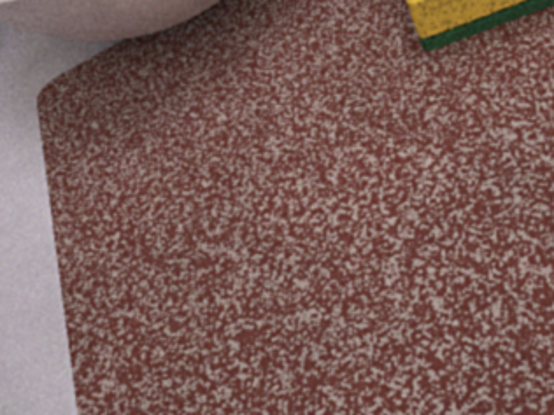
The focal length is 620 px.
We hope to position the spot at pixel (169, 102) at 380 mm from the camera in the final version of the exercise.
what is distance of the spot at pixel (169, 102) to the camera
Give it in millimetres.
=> 306 mm
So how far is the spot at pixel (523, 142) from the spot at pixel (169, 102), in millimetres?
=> 166 mm
